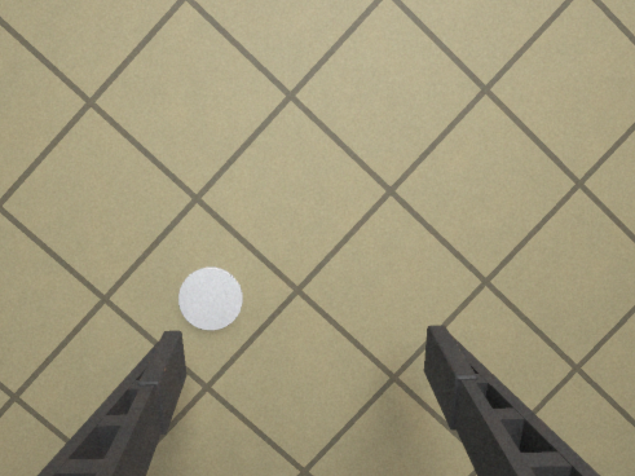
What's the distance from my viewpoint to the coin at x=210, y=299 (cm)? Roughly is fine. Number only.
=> 15
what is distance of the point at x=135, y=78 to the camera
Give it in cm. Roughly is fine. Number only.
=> 14
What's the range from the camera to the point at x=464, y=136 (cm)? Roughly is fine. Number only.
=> 15
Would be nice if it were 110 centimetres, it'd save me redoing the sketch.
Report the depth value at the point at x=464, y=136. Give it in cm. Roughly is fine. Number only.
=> 15
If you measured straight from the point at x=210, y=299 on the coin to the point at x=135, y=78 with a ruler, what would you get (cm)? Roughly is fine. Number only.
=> 8
